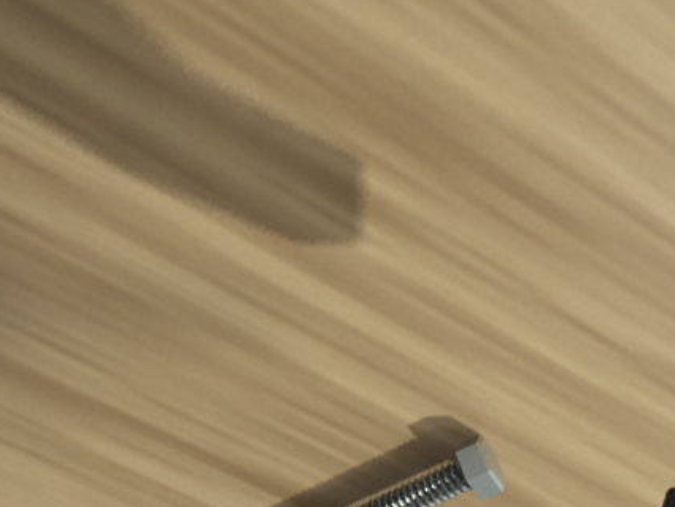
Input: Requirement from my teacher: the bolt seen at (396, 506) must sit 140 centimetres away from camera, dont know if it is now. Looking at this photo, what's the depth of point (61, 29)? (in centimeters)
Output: Depth: 12.8 centimetres.
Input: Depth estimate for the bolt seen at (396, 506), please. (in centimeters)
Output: The camera is 16.4 centimetres from the bolt seen at (396, 506).
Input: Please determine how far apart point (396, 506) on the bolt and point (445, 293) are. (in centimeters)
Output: Approximately 4.1 centimetres.
